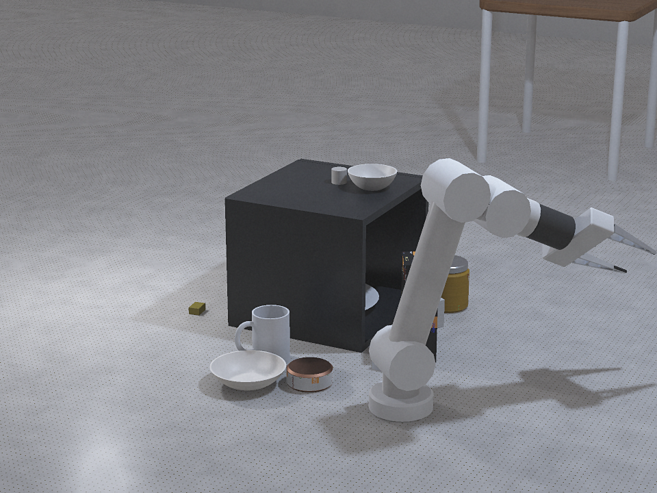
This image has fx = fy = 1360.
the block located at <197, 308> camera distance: 9.1 ft
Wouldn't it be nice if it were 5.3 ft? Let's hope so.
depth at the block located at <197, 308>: 9.1 ft
